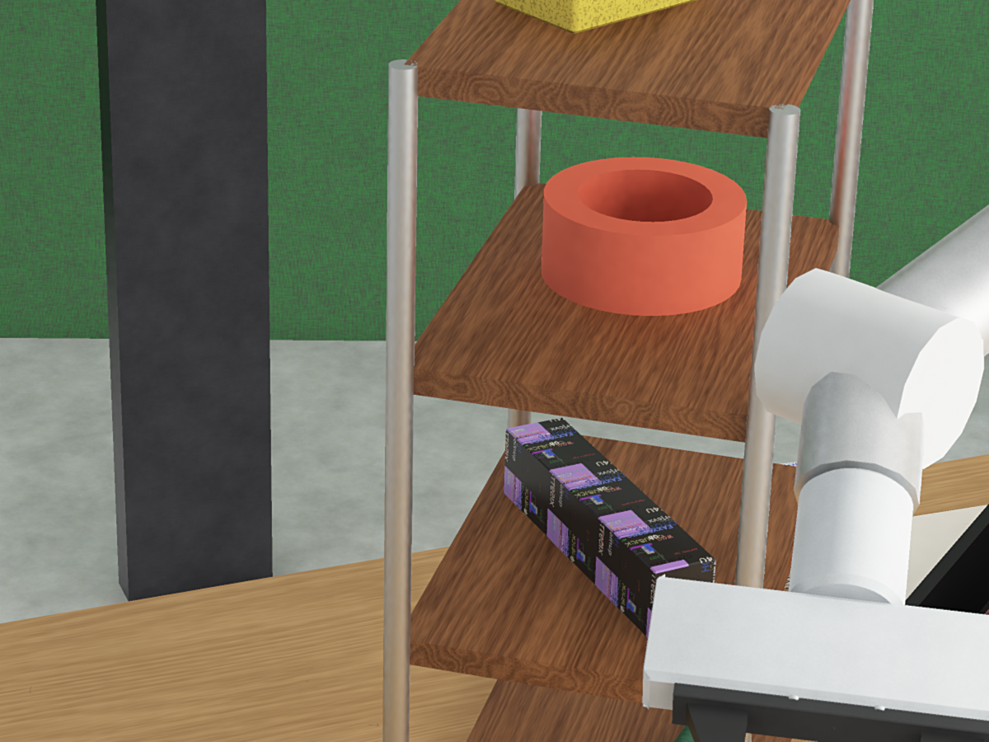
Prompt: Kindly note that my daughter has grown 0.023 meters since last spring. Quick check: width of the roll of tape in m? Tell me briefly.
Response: Maybe 0.11 meters.

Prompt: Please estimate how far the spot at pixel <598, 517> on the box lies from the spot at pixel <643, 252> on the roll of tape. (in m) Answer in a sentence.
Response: My estimate is 0.16 meters.

